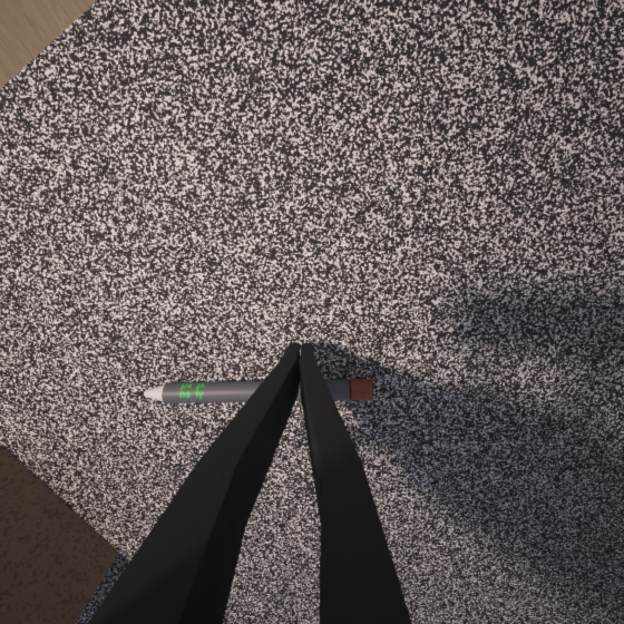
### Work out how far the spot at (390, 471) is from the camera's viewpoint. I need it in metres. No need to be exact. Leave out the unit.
0.17

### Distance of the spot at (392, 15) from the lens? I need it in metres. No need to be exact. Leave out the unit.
0.12

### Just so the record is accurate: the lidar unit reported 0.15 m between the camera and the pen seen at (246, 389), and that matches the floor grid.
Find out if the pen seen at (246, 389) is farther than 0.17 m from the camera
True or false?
false

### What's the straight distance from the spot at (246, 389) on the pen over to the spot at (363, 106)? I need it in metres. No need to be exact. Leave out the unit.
0.14

